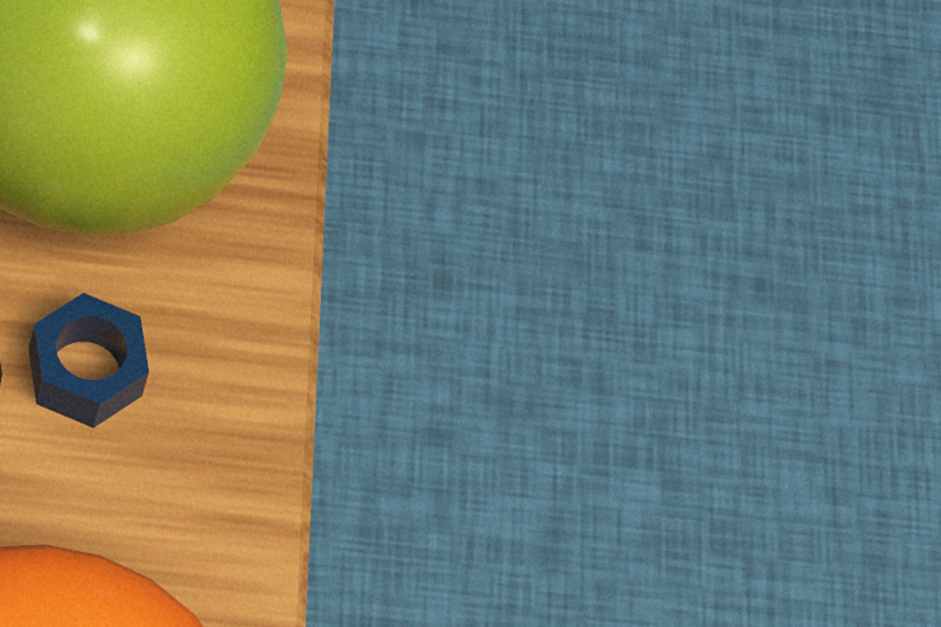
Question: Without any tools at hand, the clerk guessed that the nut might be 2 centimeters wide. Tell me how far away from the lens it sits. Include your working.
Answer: Actual size: about 2.2 cm
Endpoints: (31, 336), (145, 384)
Size in pixels = sqrt((145 - 31)^2 + (384 - 336)^2) = 124 px
Focal length: about 4100 px
Distance = focal length * actual size / size in pixels = 4100 * 2.2 / 124 = 72.7 cm
